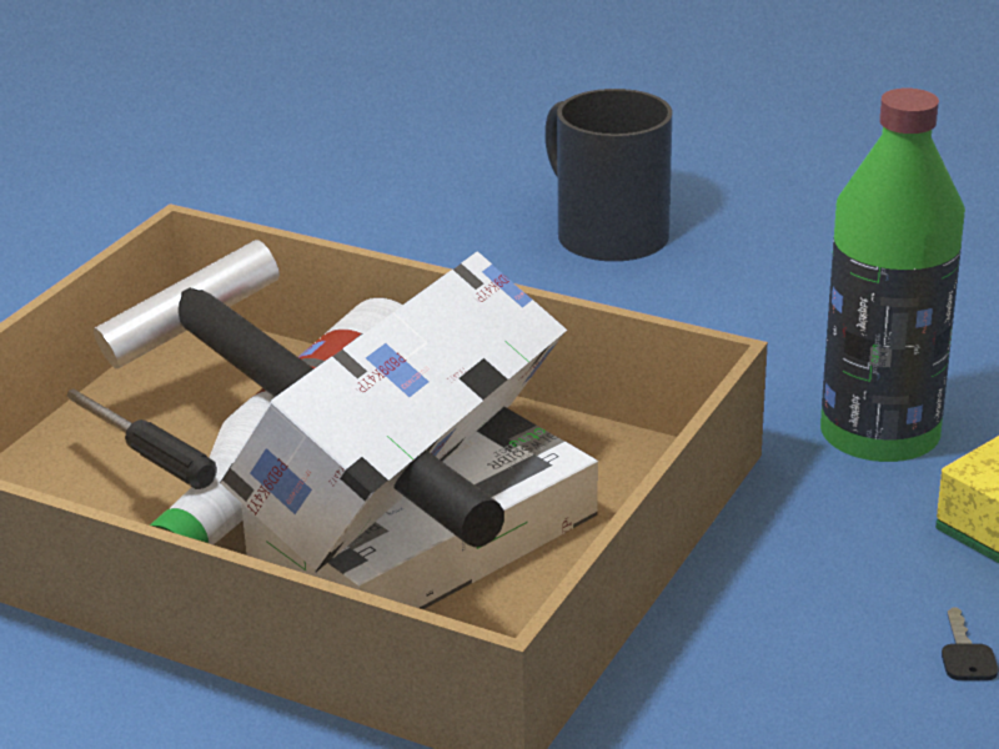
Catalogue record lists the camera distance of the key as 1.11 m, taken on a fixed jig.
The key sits 1.11 m from the camera.
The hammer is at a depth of 1.2 m.
